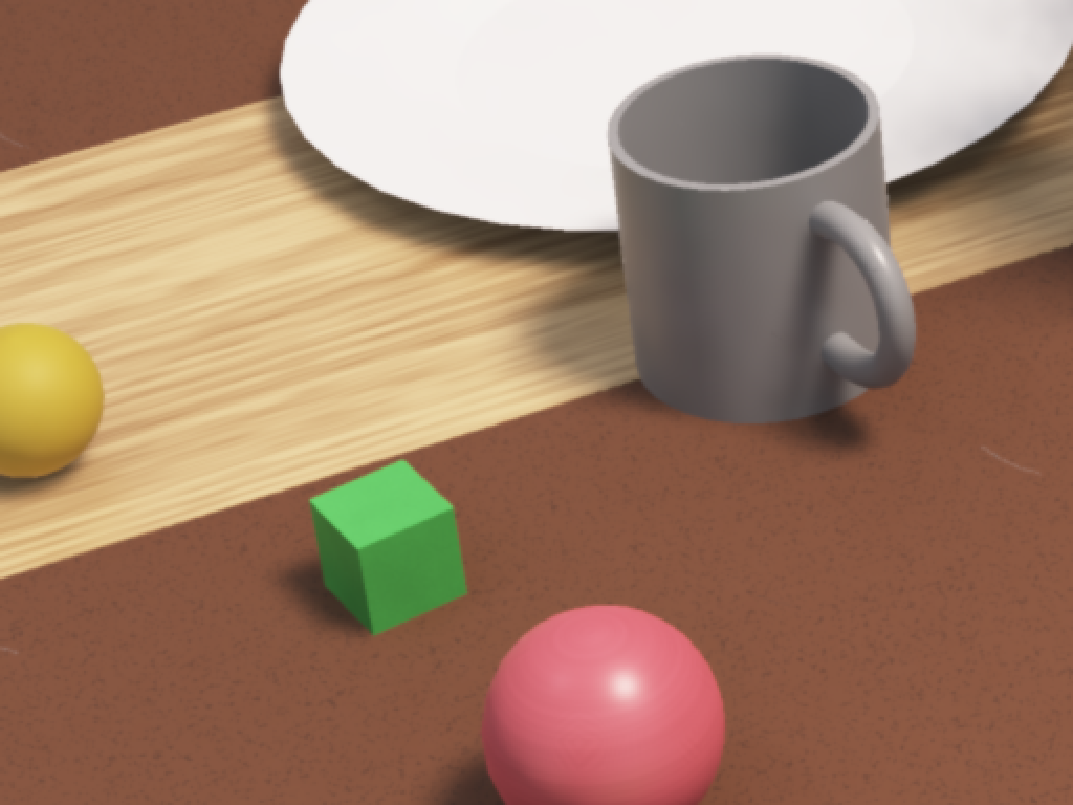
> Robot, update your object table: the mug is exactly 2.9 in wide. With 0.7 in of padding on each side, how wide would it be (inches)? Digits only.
4.3
